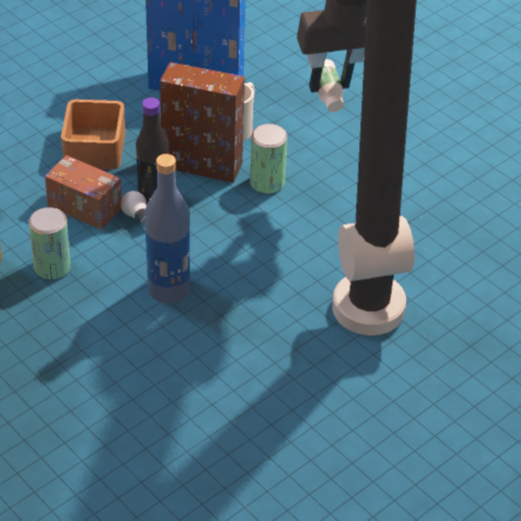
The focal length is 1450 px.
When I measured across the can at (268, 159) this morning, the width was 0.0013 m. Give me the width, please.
Roughly 0.06 m. The 0.0013 m figure must have the wrong number or unit.
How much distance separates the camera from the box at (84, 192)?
2.63 m
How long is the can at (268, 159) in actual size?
0.13 m
